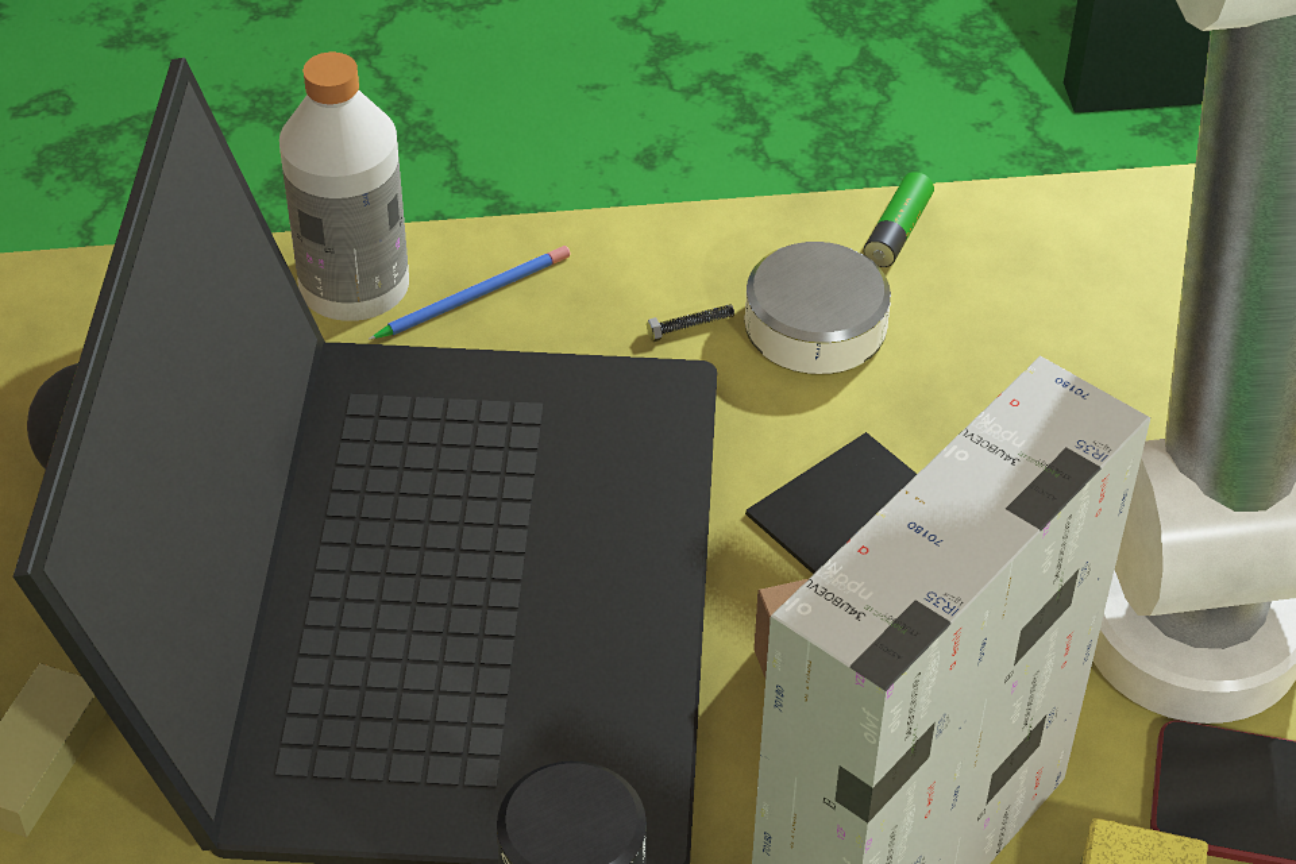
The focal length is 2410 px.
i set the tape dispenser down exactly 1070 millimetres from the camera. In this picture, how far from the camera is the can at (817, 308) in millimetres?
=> 1402 millimetres.
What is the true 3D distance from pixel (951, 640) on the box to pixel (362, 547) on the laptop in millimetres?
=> Roughly 445 millimetres.
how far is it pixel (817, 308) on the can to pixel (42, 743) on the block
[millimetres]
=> Just about 502 millimetres.
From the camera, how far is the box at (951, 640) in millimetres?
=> Looks like 958 millimetres.
